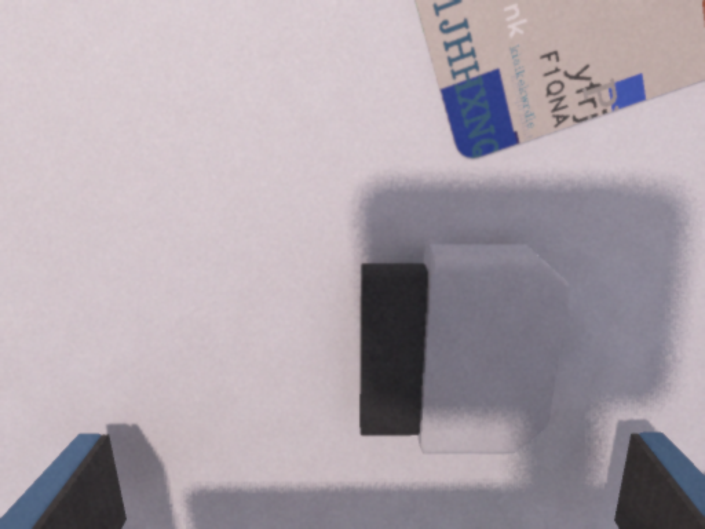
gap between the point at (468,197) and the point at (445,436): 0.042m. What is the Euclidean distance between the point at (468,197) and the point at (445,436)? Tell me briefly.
Straight-line distance, the point at (468,197) to the point at (445,436): 0.042m.
